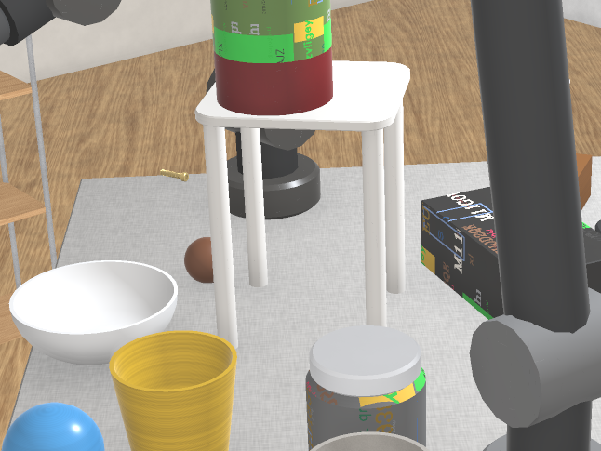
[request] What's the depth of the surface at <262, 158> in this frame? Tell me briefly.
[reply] Estimated at 1425 millimetres.
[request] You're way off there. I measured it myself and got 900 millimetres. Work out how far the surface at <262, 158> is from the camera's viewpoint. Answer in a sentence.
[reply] The depth is 900 millimetres.
